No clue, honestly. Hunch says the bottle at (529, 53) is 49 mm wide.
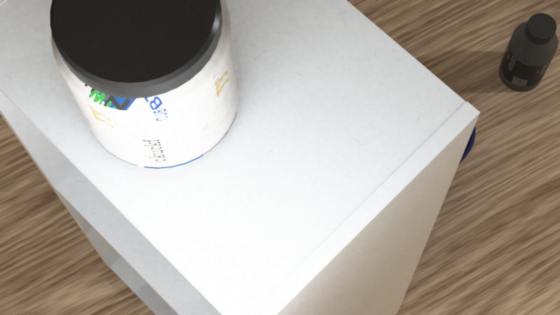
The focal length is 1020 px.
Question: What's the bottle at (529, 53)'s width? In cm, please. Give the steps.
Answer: Distance: about 107.8 cm
Edges: (509, 41), (550, 62)
Apparent span = sqrt((550 - 509)^2 + (62 - 41)^2) = 46 px
Real span = distance * apparent span / focal length = 107.8 * 46 / 1020 = 4.9 cm
